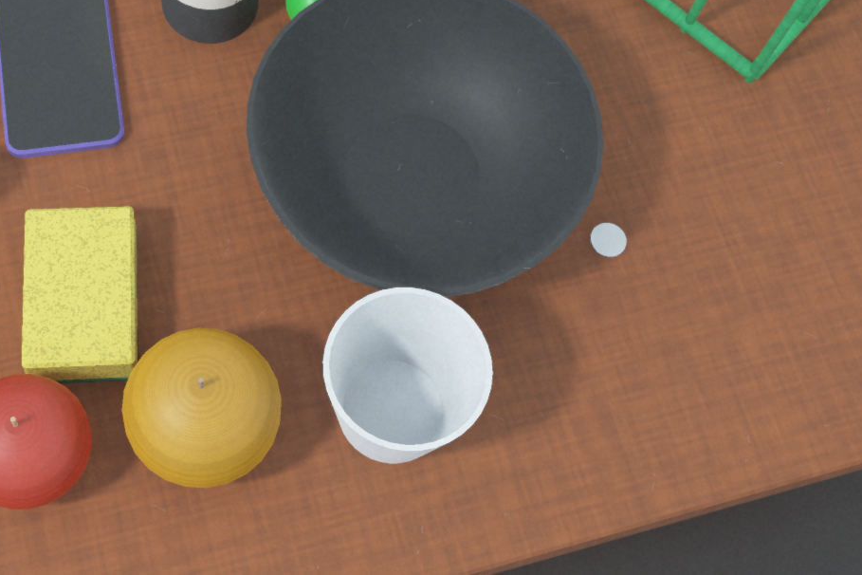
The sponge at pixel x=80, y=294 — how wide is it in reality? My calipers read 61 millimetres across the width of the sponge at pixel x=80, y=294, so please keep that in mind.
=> 61 millimetres
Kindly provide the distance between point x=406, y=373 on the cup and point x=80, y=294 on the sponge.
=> around 185 millimetres
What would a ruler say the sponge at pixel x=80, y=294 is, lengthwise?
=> around 96 millimetres
